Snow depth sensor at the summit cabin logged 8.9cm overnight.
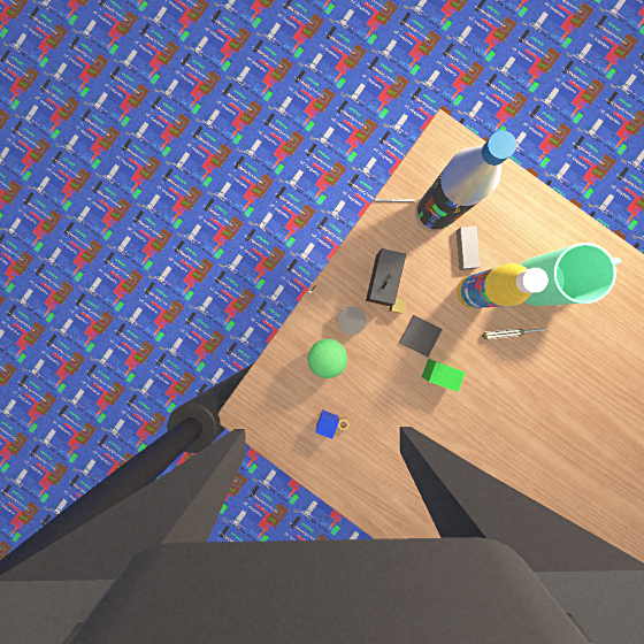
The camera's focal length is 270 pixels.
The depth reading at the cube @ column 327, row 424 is 45.8cm.
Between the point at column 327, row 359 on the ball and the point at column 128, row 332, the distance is 111.9cm.
